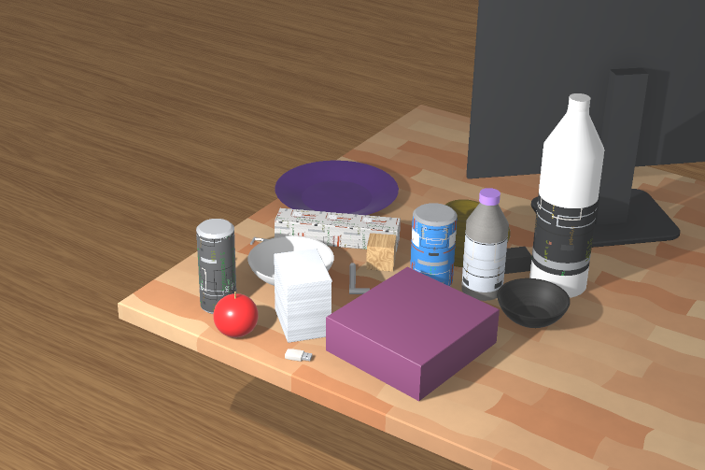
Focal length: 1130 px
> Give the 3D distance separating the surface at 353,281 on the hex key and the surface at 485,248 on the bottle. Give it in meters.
0.21
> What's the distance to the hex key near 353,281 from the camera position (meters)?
1.71
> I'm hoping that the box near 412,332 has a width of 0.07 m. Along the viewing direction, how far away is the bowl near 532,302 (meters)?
1.68
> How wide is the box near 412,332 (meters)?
0.18
